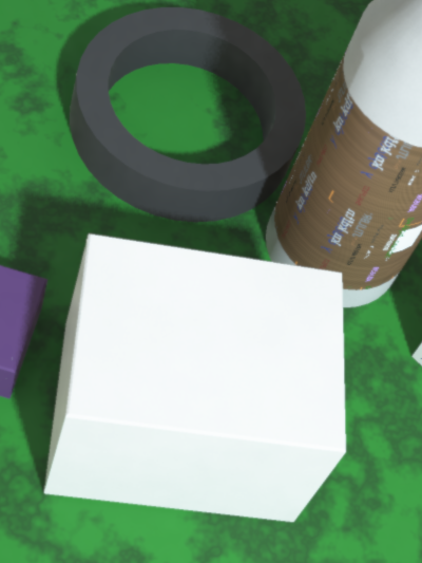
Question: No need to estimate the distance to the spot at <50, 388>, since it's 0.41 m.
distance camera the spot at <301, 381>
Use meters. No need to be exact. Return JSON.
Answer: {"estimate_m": 0.36}

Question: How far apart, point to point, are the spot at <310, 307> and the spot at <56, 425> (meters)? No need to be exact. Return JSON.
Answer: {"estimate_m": 0.09}

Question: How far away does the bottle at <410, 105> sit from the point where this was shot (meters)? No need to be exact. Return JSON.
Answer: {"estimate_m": 0.36}

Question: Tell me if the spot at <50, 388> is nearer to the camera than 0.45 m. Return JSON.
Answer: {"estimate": true}

